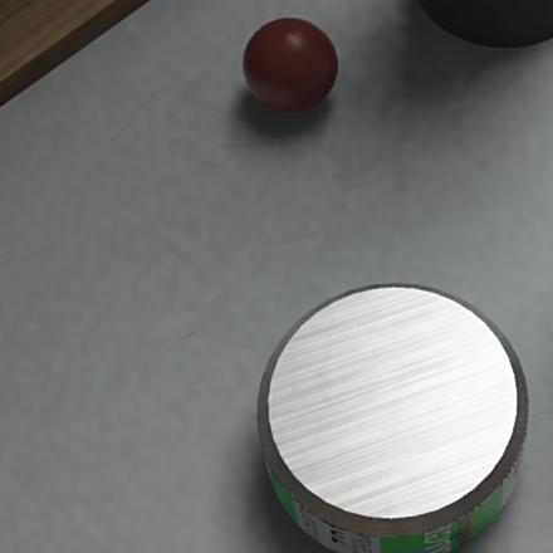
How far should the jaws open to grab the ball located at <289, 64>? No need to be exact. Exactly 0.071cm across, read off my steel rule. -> That 0.071cm doesn't fit this picture. I'd estimate 4cm.
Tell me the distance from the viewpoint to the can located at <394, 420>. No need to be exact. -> approximately 40cm
